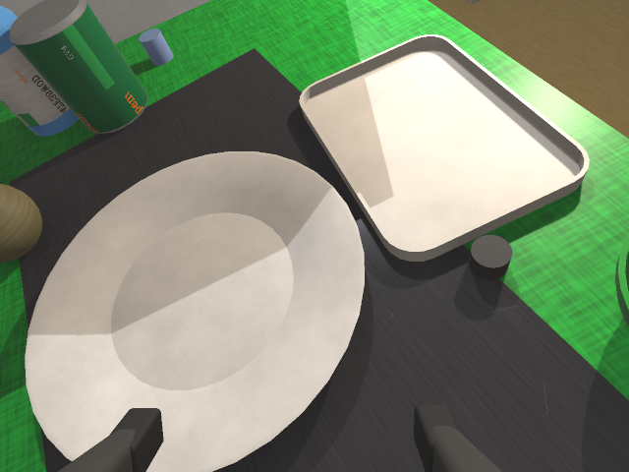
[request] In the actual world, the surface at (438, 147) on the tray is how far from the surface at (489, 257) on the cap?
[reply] ~4.4 inches
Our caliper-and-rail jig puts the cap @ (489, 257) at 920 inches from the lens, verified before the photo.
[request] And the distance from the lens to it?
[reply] About 9.8 inches, going by the photo. Is 920 inches a typo?
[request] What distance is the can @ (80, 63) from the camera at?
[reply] ~14.7 inches
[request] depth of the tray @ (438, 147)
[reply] ~12.7 inches
